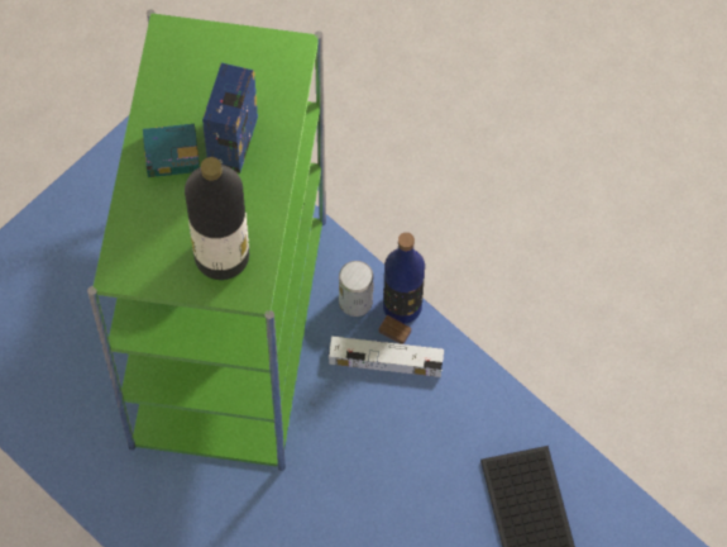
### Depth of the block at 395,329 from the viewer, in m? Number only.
4.3

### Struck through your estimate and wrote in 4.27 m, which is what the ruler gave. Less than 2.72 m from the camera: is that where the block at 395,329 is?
Nope.

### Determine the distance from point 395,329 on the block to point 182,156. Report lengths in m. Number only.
0.81

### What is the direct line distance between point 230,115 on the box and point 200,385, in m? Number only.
0.66

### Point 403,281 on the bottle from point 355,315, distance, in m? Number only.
0.2

